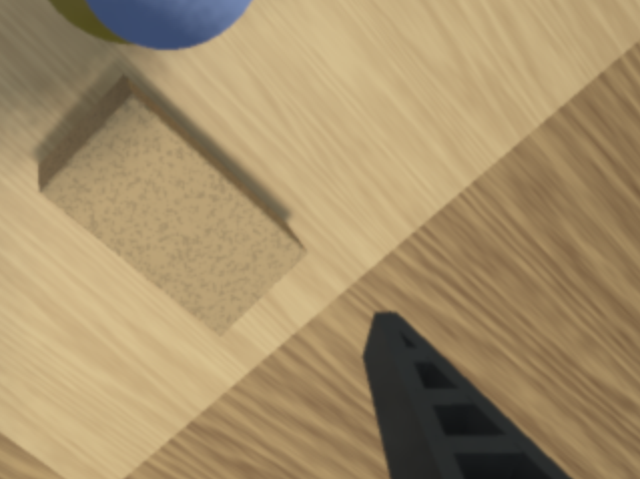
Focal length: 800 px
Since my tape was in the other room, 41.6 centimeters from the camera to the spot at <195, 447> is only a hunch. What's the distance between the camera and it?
32.8 centimeters
